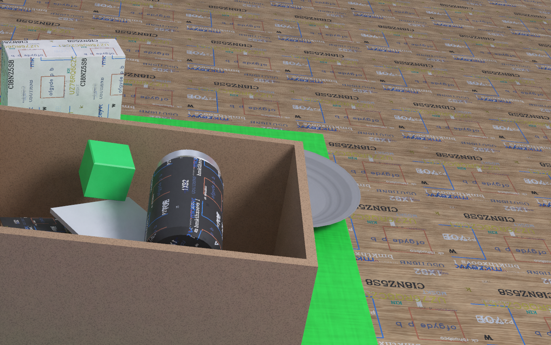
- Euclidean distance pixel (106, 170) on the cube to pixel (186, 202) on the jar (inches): 5.7
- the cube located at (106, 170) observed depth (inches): 43.5
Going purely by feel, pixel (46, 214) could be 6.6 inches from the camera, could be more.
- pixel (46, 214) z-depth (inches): 48
